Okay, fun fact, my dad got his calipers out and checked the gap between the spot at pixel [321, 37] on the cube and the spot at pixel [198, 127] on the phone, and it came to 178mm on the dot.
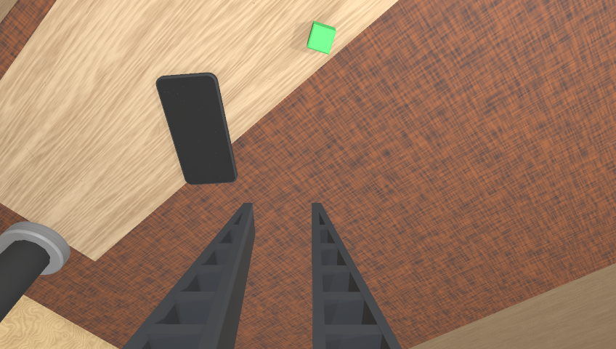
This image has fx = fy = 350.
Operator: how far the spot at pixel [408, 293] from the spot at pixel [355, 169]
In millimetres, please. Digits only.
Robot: 260
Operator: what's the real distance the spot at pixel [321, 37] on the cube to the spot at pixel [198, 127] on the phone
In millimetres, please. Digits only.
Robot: 178
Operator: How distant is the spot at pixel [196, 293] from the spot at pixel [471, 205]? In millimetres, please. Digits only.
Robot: 473
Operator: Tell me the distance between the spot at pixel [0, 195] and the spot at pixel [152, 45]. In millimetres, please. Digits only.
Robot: 321
